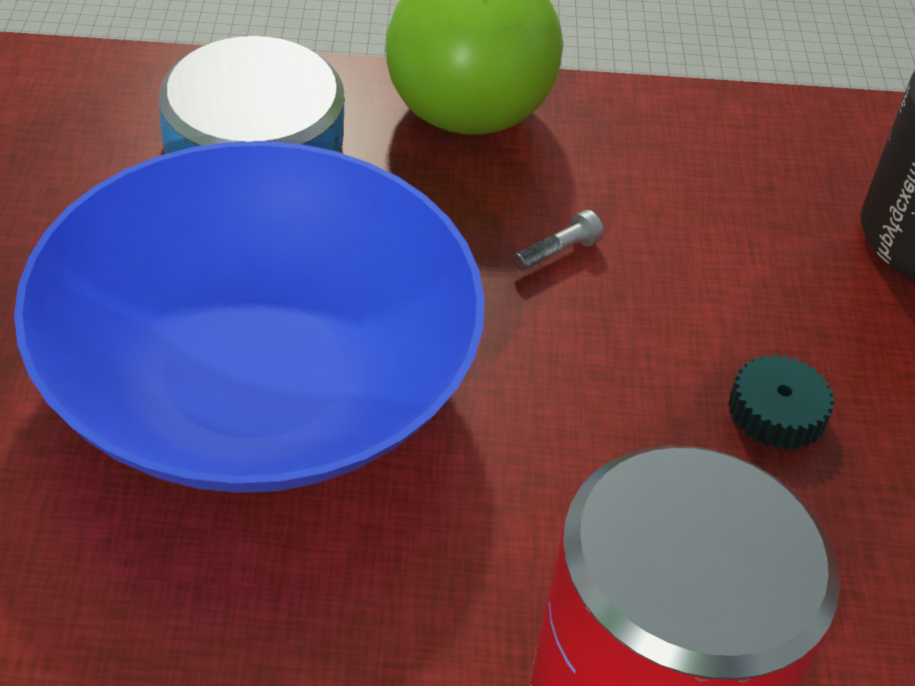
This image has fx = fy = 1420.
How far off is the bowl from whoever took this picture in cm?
About 58.9 centimetres.
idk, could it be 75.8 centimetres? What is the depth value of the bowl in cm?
About 58.9 centimetres.
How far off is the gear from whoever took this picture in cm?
About 54.6 centimetres.
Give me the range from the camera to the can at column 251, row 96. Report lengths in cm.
About 64.4 centimetres.
